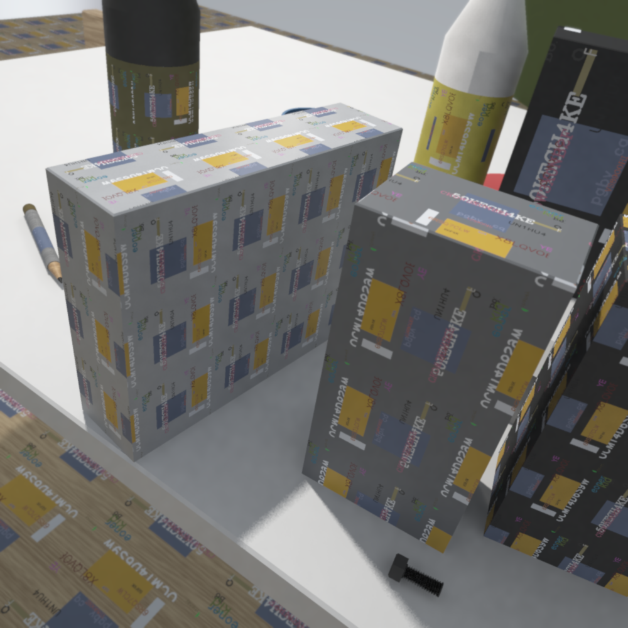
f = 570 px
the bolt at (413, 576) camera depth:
11.6in
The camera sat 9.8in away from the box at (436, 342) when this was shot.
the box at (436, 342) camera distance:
9.8in
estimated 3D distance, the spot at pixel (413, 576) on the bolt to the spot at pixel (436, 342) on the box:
5.1in
